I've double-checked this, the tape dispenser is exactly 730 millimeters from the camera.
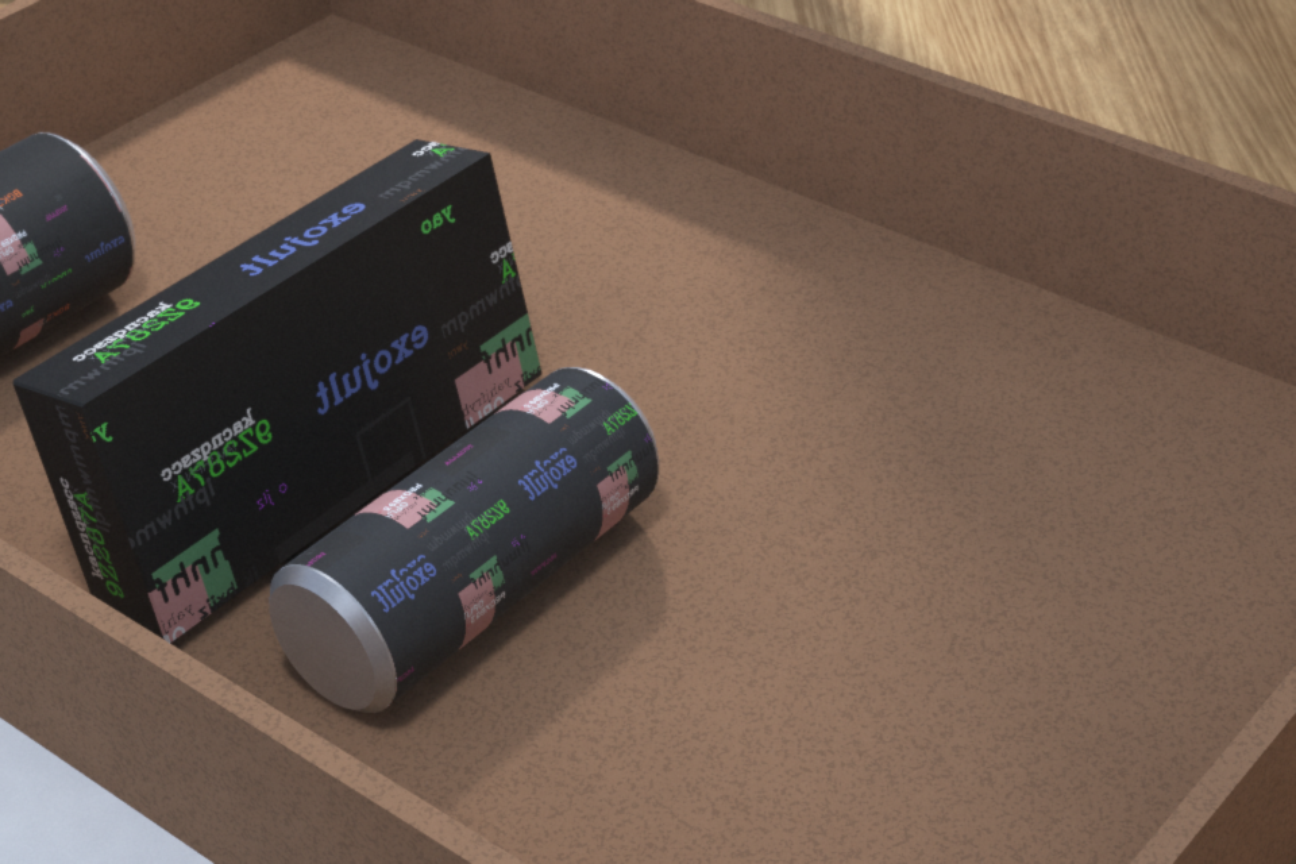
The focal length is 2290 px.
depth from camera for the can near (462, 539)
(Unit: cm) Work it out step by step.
True size ≈ 5.2 cm
Opposite edges: (414, 472), (518, 601)
Apparent size = √((518 − 414)² + (601 − 472)²) = 166 px
Distance from the camera = focal length × true size ÷ apparent size = 2290 × 5.2 ÷ 166 = 71.7 cm
